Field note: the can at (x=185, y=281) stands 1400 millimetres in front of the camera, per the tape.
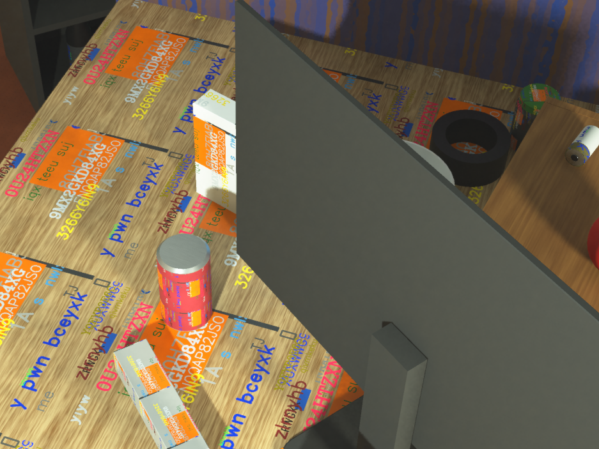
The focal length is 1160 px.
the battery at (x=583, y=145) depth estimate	1338 millimetres
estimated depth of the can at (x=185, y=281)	1400 millimetres
